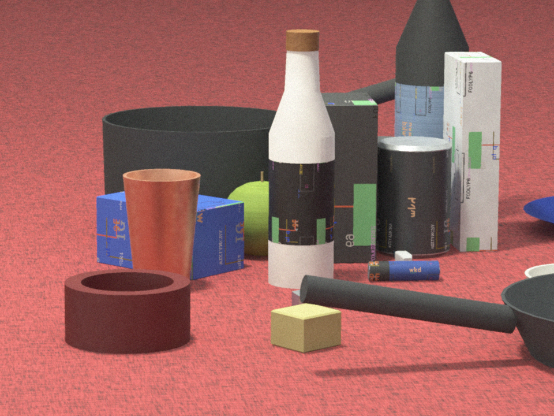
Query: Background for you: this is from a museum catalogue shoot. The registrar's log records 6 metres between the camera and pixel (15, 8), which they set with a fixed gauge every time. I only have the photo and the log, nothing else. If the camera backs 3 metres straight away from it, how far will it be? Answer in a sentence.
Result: Going by the figure you gave, it's 9 metres.
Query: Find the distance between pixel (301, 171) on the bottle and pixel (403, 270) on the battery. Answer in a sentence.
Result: The straight-line distance between pixel (301, 171) on the bottle and pixel (403, 270) on the battery is 0.17 metres.
